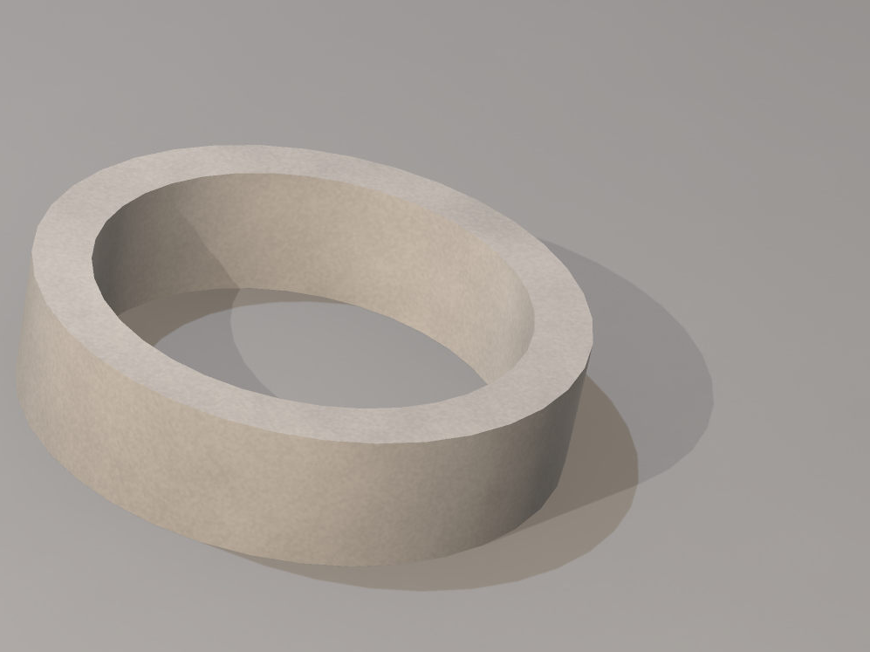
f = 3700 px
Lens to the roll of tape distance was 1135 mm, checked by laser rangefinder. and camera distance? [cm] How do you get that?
Depth ≈ 113.5 cm (as stated)
There's nothing to calculate: the depth is 113.5 cm.
